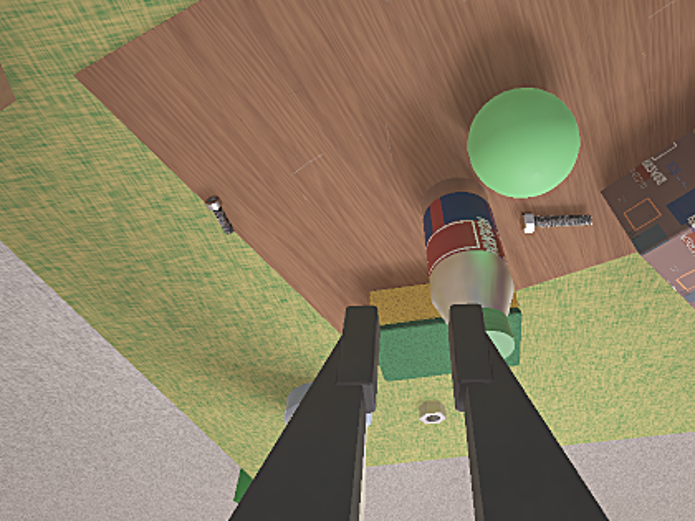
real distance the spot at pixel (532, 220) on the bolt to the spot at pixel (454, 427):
13.5 inches
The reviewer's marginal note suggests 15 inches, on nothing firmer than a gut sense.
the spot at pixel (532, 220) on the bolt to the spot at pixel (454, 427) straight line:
13.5 inches
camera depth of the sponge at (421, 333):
12.4 inches
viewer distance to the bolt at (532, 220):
10.6 inches
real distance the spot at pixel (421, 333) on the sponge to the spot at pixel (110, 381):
73.5 inches
